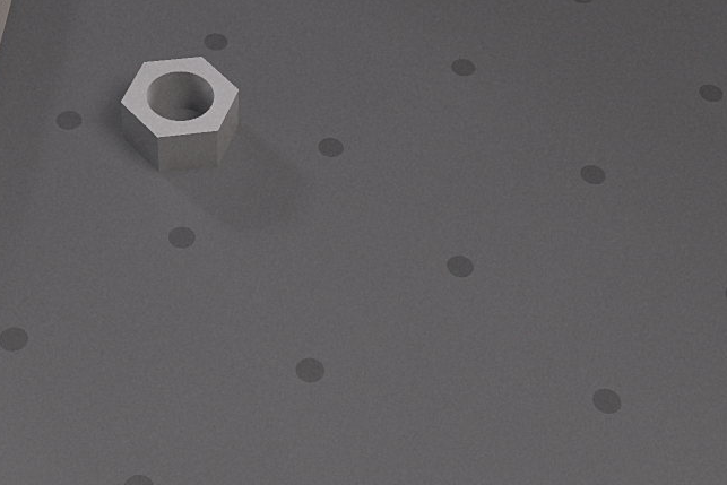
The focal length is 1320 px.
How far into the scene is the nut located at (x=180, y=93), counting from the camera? About 0.339 meters.
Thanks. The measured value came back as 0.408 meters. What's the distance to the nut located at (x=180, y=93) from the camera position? 0.408 meters.
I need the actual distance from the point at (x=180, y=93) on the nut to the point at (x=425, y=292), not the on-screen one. About 0.1 meters.
